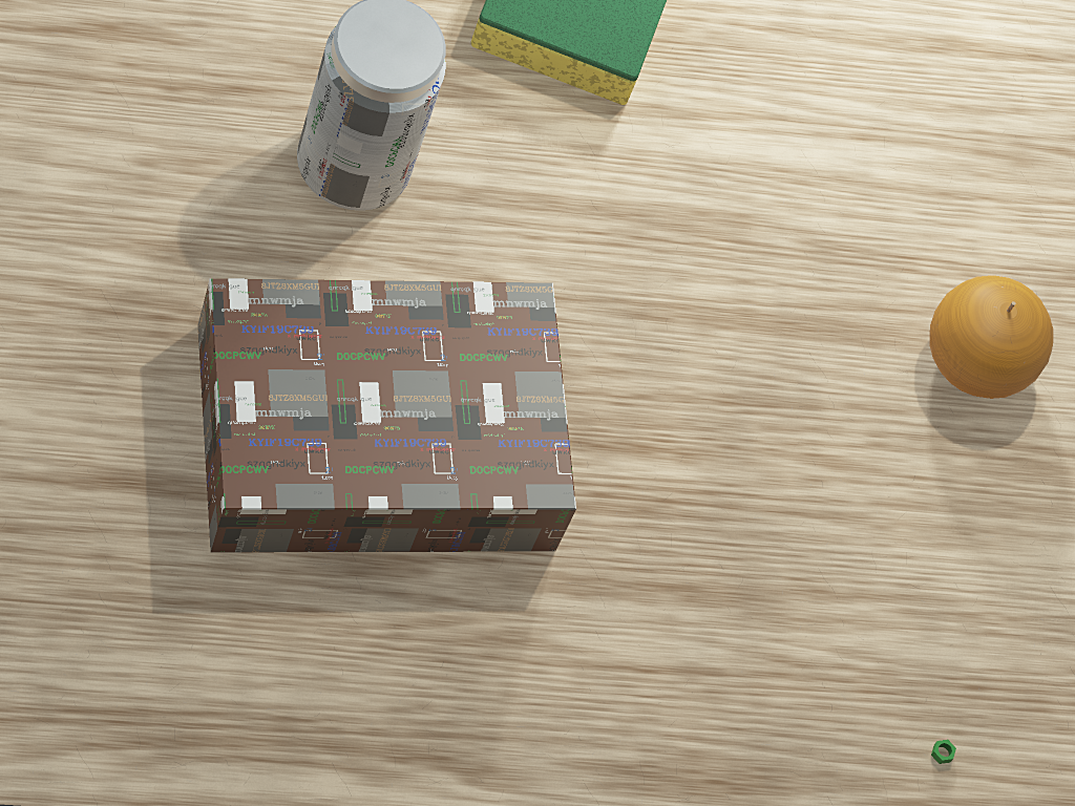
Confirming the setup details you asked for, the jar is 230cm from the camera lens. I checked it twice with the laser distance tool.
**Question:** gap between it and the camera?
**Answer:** 230cm

